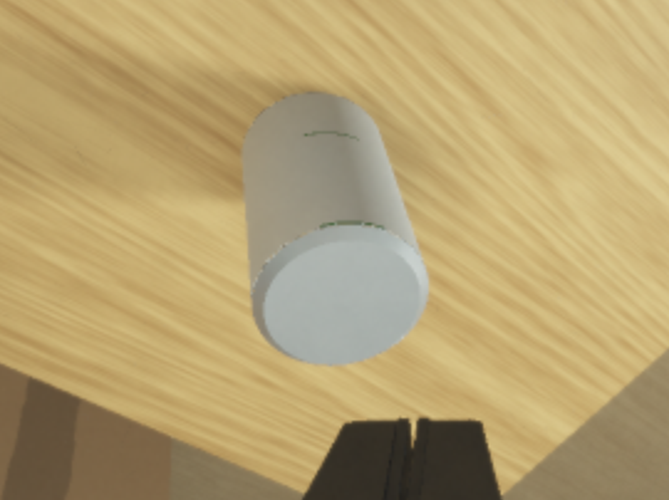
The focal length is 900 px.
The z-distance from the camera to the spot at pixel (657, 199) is 484 mm.
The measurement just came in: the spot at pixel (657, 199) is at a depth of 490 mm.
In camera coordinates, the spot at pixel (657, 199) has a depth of 490 mm.
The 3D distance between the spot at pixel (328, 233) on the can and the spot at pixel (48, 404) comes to 744 mm.
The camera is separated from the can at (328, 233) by 331 mm.
